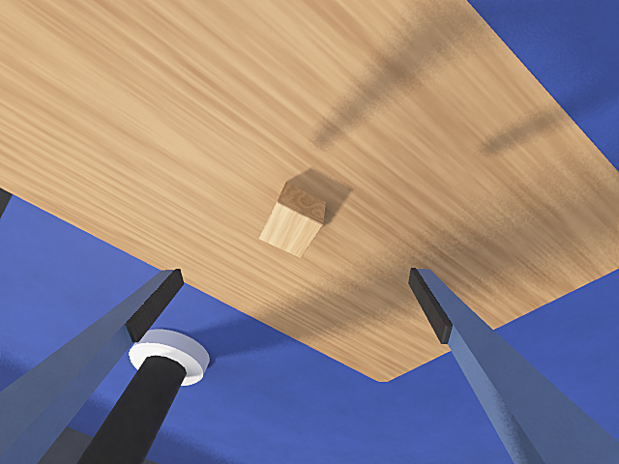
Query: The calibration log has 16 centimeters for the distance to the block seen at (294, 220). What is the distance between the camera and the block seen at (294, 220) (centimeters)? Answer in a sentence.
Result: The range from the camera to the block seen at (294, 220) is 16 centimeters.
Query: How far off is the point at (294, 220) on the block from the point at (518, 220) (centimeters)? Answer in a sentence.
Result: The straight-line distance between the point at (294, 220) on the block and the point at (518, 220) is 15.4 centimeters.
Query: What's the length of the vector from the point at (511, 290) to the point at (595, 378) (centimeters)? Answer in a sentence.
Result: The 3D distance between the point at (511, 290) and the point at (595, 378) comes to 17.1 centimeters.
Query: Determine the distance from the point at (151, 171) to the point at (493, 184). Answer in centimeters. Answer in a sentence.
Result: The vector from the point at (151, 171) to the point at (493, 184) has a length of 23.3 centimeters.
